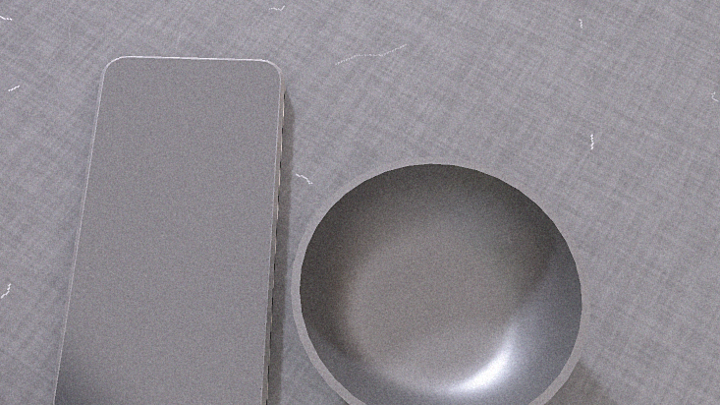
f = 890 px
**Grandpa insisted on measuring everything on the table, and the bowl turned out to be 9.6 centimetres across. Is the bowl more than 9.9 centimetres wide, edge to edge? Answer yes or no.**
No.

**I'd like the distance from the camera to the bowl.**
31.5 centimetres.

